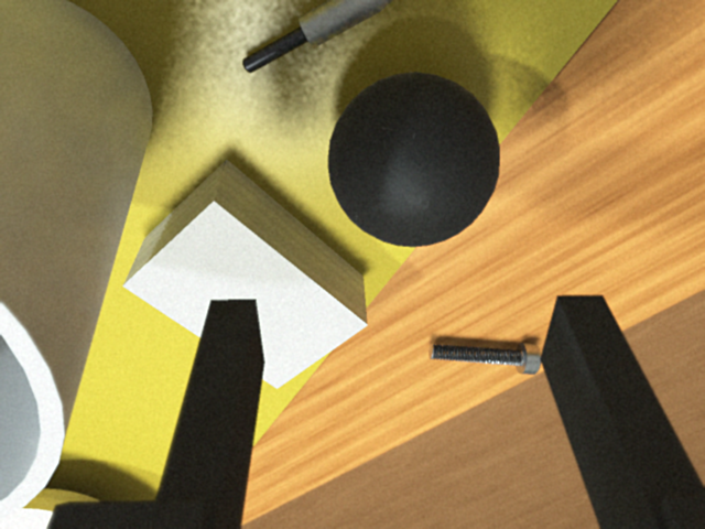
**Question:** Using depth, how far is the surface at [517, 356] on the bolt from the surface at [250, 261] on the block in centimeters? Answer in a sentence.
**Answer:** I'd say 10.8 centimetres.

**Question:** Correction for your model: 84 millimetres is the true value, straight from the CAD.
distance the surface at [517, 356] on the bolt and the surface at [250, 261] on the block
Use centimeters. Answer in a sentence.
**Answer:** No need to estimate: it's 8.4 centimetres.

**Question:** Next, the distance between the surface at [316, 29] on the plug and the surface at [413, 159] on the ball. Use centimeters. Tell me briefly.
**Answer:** Straight line: 3.3 centimetres.

